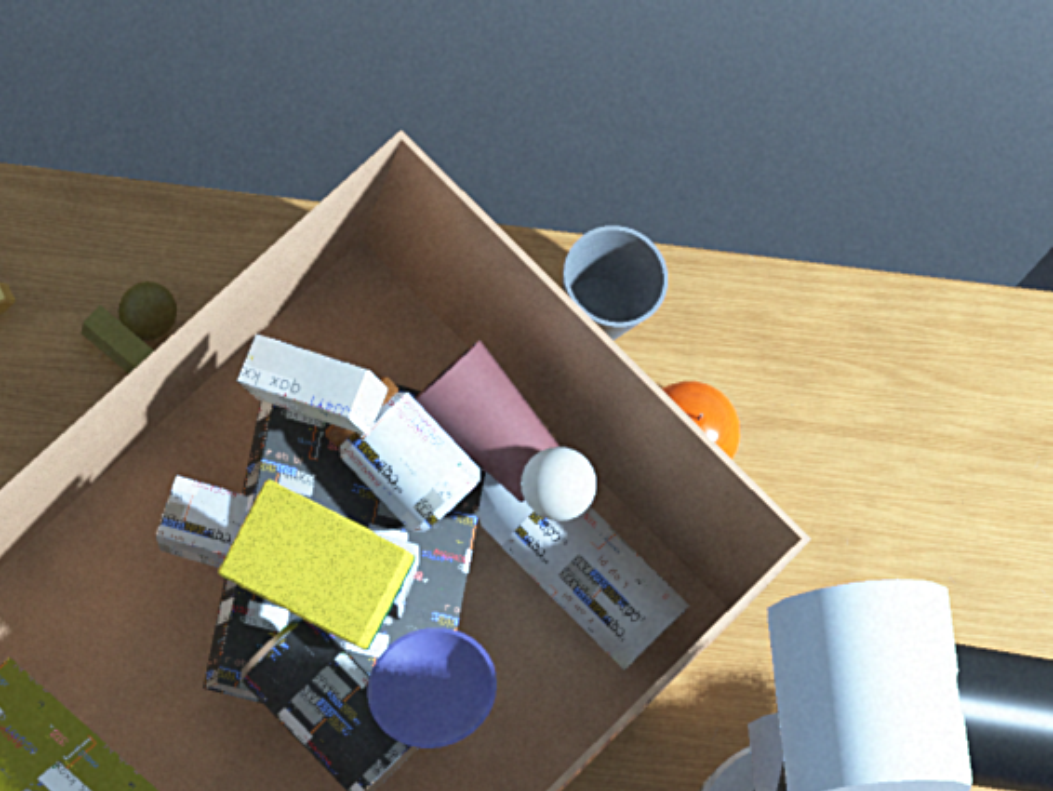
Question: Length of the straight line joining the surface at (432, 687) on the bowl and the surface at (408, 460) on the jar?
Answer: 0.16 meters

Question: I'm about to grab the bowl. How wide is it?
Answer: 0.09 meters

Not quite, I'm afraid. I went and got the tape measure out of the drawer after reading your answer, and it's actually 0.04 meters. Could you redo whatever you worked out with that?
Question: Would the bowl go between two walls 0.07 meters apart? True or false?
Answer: True

